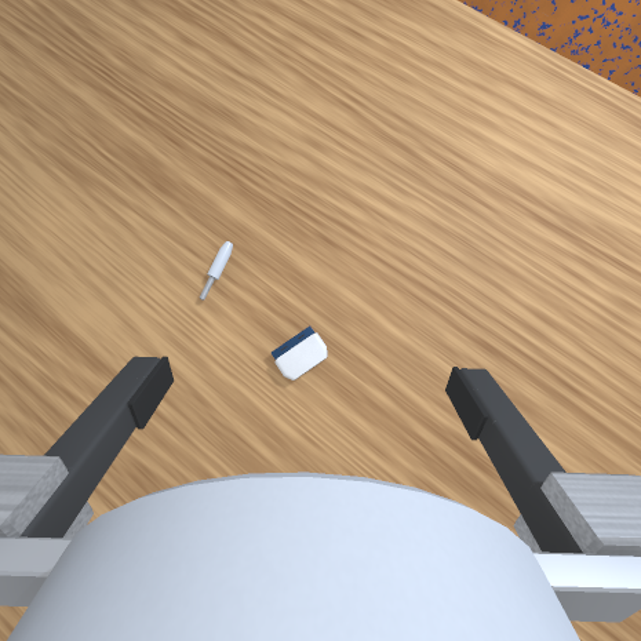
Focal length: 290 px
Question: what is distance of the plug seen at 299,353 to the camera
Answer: Close to 7.7 inches.

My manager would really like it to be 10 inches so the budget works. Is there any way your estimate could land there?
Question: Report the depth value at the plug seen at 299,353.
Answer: Approximately 7.7 inches.

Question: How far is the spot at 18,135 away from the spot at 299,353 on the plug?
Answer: It comes to 11.8 inches.

